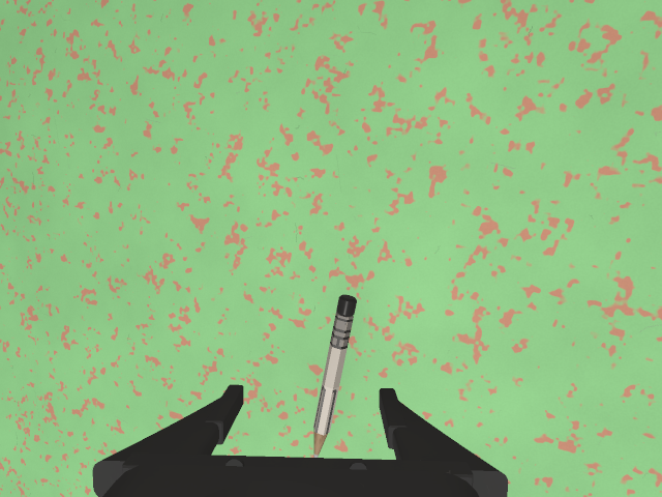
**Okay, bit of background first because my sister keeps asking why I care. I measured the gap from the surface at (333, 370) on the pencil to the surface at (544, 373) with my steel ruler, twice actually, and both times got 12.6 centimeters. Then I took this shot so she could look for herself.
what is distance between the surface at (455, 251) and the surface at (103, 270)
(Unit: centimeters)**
27.6 centimeters

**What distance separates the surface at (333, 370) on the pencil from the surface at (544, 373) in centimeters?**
12.6 centimeters

